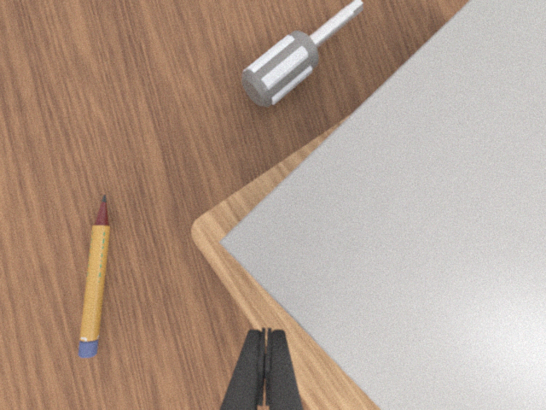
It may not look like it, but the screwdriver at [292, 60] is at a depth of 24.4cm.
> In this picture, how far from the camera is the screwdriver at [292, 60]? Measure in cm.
24.4 centimeters
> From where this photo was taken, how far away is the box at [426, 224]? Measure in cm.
18.3 centimeters
